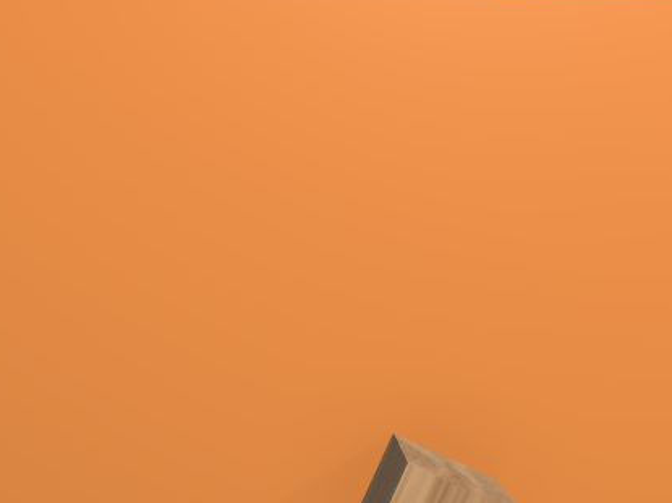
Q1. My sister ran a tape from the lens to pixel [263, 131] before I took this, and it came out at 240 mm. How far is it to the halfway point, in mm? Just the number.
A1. 120

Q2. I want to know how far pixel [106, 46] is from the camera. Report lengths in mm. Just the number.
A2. 238

